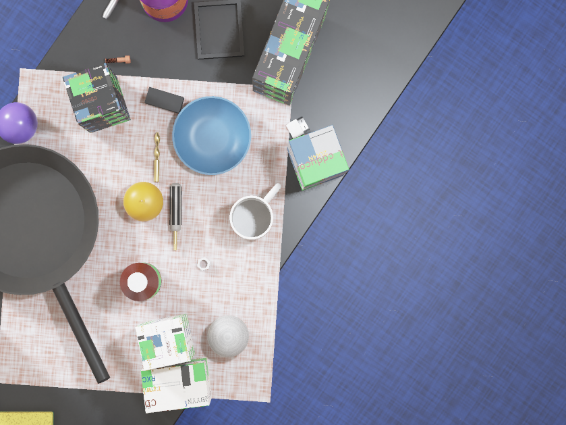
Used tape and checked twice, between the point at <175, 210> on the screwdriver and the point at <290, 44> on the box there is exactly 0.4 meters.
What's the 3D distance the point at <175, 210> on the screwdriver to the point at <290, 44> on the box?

0.4 meters

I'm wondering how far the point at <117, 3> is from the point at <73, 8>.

0.7 meters

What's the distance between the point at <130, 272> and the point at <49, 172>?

0.3 meters

